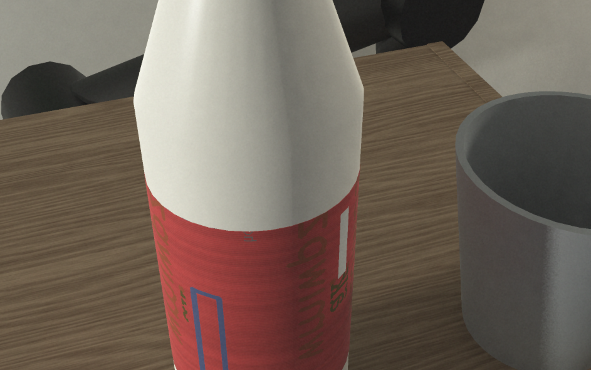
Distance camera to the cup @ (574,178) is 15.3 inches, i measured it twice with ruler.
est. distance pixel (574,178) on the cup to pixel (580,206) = 0.6 inches
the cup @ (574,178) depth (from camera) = 15.3 inches
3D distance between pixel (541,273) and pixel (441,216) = 5.8 inches
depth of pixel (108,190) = 18.9 inches
